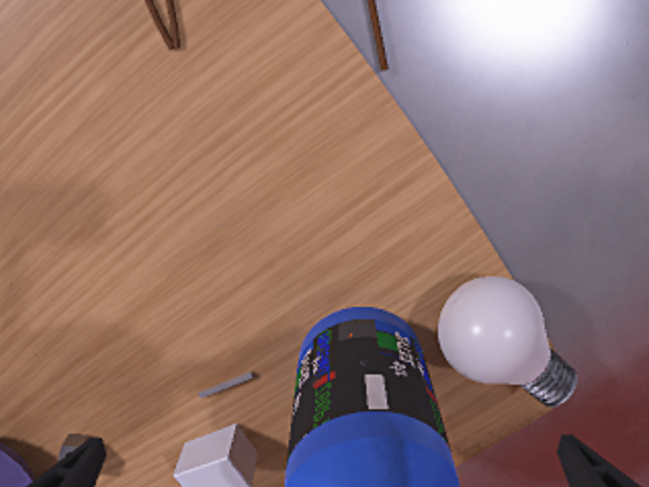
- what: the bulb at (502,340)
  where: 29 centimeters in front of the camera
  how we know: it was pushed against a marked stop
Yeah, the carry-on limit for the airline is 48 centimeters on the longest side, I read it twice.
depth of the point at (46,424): 39 centimeters
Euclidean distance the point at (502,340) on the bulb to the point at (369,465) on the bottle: 11 centimeters
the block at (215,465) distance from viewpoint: 35 centimeters
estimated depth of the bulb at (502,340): 29 centimeters
